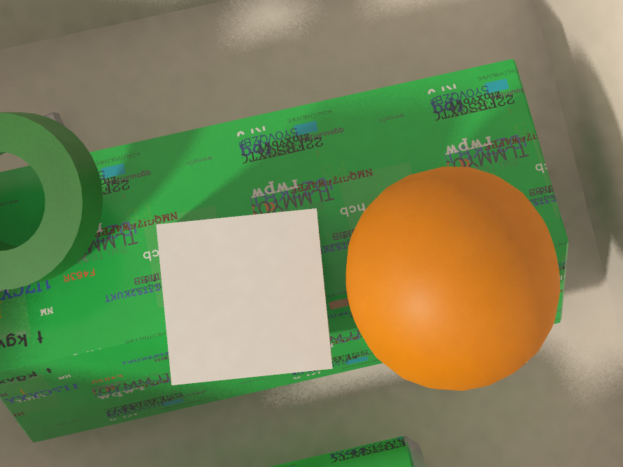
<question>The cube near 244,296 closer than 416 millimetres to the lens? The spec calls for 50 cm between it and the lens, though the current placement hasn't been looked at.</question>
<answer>no</answer>
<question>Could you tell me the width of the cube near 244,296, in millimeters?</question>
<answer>50 millimetres</answer>
